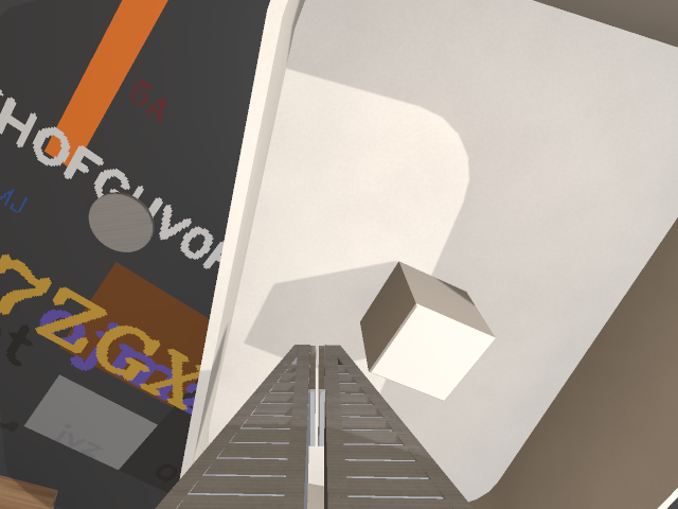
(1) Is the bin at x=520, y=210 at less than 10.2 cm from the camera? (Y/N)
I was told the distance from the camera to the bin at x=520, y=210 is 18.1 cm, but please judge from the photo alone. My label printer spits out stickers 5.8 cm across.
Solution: N
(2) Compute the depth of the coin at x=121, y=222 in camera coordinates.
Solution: 12.8 cm
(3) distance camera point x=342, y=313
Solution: 14.6 cm
